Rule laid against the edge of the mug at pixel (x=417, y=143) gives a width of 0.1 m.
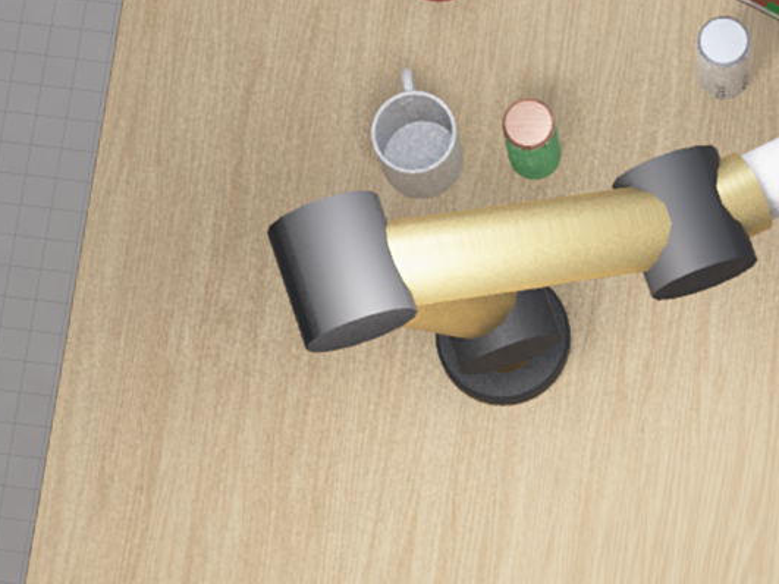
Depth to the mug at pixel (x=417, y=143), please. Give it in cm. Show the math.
Physical size: about 10.0 cm, as given
Opposite edges: (380, 107), (454, 181)
Size in the image = sqrt((454 - 380)^2 + (181 - 107)^2) = 105 px
Focal length: about 3950 px
Depth = focal length * physical size / size in the image = 3950 * 10.0 / 105 = 376.2 cm
